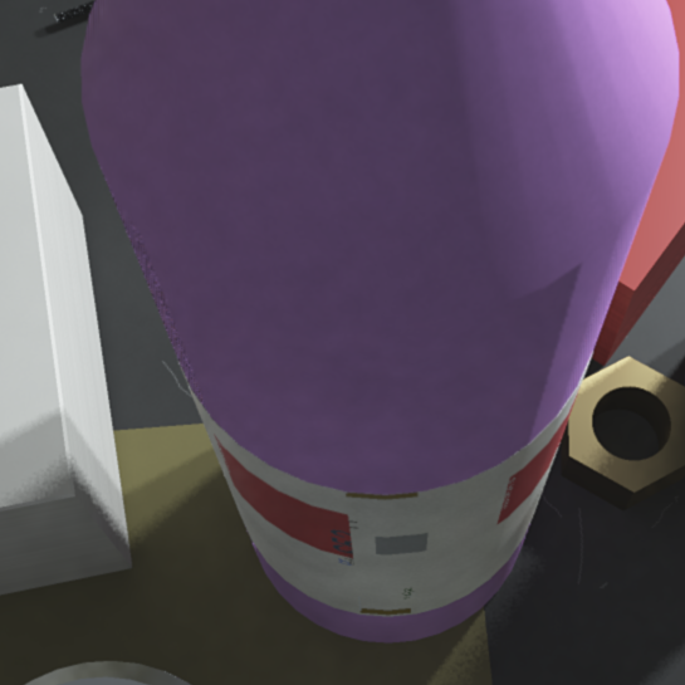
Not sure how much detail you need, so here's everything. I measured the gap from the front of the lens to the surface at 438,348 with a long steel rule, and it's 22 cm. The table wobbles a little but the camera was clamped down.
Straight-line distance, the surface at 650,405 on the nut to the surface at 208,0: 33.5 cm.
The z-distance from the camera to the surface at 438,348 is 22 cm.
